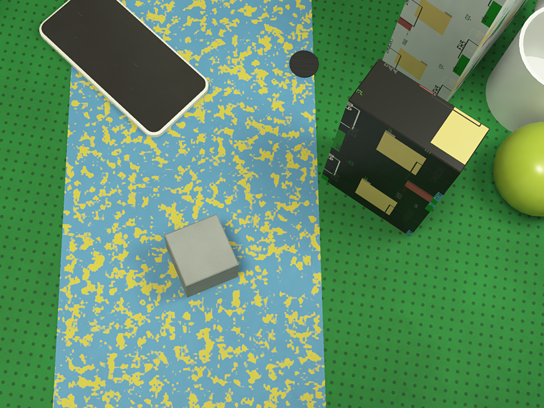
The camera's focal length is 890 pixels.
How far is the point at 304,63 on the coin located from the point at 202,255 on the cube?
Estimated: 20.4 cm.
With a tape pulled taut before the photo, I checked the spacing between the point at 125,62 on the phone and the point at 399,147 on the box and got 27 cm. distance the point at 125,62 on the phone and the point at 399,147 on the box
I'll go with the given 27 cm.
